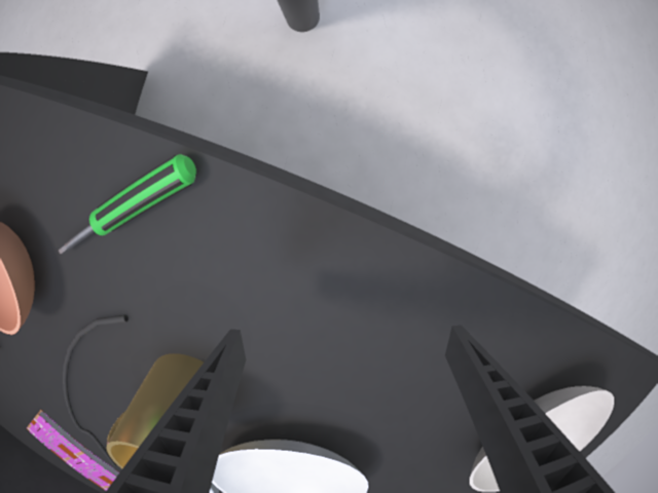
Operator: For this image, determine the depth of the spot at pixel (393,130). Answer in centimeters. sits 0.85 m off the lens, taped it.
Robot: 85 centimetres
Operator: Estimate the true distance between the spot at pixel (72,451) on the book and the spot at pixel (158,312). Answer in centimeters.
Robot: 41.1 centimetres
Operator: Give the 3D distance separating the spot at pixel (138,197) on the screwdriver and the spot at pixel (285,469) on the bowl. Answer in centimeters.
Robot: 30 centimetres
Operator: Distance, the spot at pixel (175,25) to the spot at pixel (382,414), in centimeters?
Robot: 107.1 centimetres
